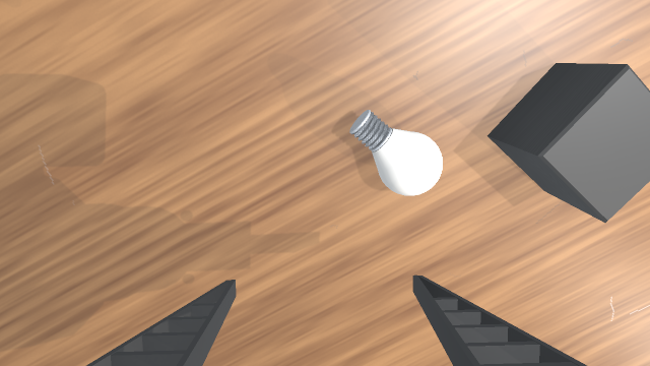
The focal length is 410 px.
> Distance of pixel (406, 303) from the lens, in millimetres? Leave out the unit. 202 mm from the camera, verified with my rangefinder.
202
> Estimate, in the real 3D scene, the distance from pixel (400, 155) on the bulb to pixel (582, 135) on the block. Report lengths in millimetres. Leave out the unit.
62
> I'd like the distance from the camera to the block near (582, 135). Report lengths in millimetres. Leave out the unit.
140
